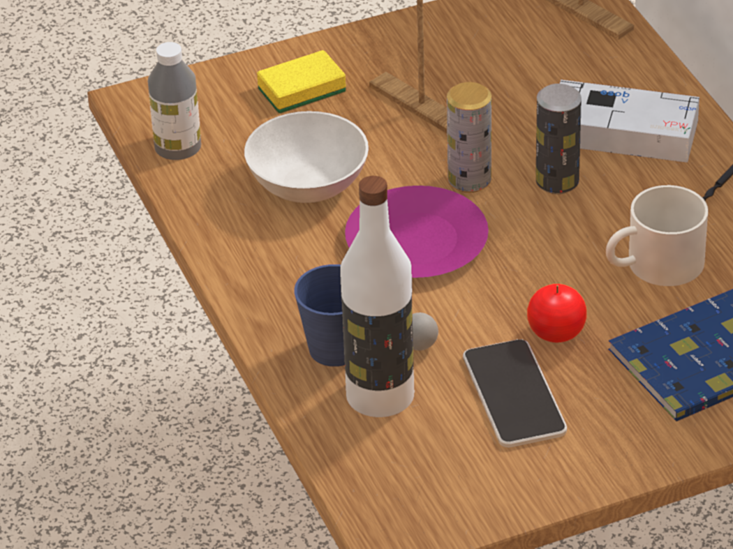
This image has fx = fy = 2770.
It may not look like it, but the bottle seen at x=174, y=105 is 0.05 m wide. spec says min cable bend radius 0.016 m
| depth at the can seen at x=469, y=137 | 2.92 m |
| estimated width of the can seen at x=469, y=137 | 0.05 m |
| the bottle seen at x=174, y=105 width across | 0.05 m |
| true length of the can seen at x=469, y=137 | 0.12 m |
